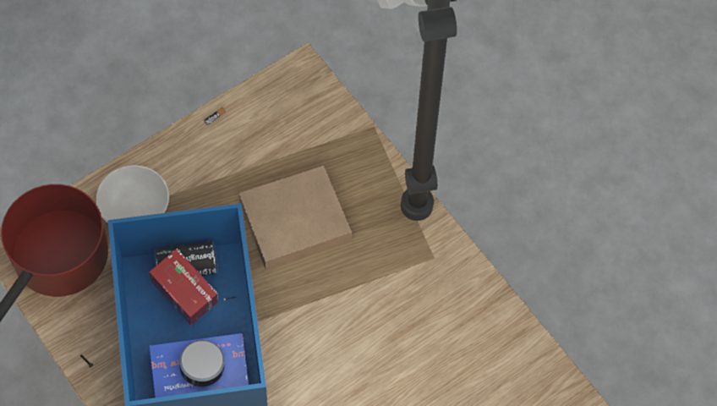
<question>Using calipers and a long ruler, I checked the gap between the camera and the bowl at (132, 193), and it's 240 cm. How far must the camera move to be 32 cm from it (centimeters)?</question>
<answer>208 cm</answer>
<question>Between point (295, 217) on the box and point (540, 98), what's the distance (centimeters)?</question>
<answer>90 cm</answer>
